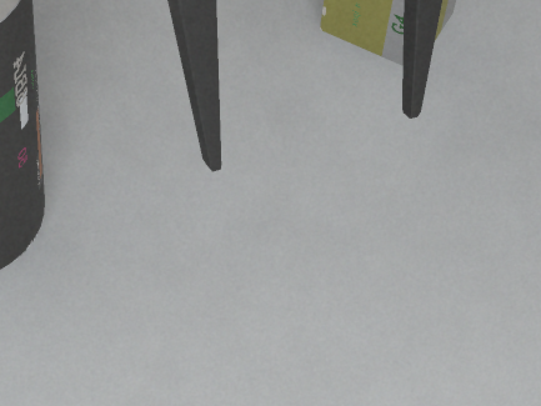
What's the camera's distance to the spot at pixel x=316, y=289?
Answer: 51.8cm
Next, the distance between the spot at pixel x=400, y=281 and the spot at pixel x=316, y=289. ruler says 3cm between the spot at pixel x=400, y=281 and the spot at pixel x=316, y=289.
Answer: 3cm
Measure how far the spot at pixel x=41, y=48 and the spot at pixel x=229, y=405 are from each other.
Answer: 17.1cm
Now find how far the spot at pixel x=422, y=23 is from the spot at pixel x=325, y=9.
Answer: 20.7cm
